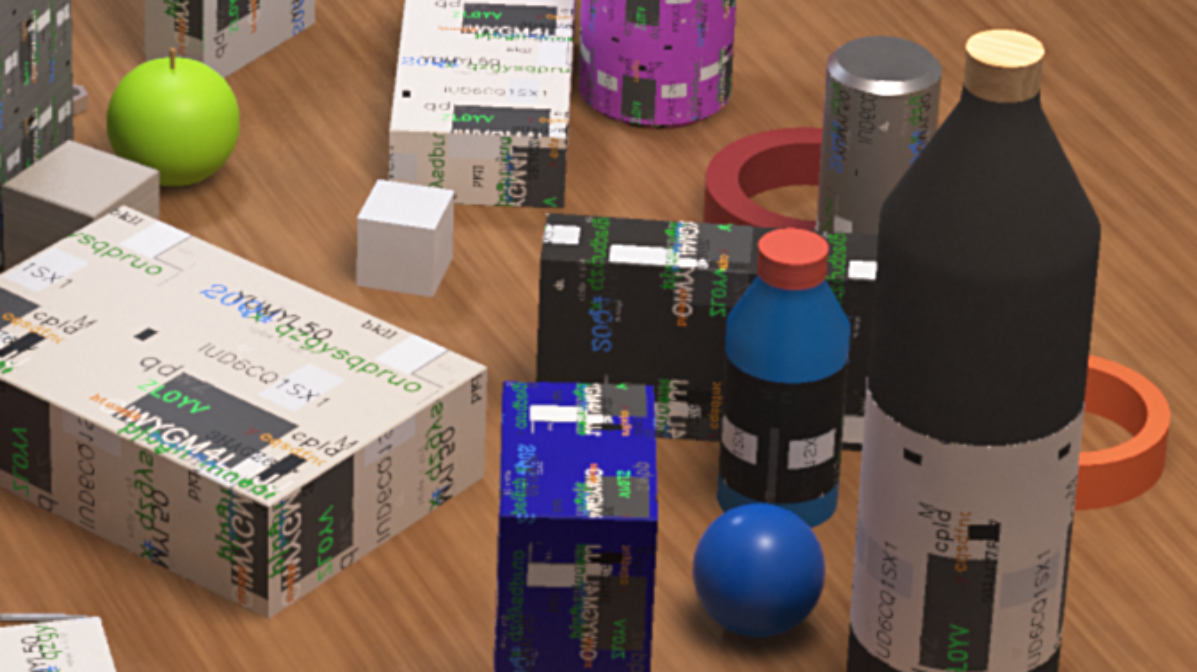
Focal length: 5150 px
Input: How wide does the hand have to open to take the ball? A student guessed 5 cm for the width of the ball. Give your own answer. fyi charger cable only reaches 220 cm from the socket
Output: roughly 6 cm
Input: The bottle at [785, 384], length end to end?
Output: roughly 12 cm
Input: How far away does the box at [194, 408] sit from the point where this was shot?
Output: roughly 223 cm
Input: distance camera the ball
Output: roughly 216 cm
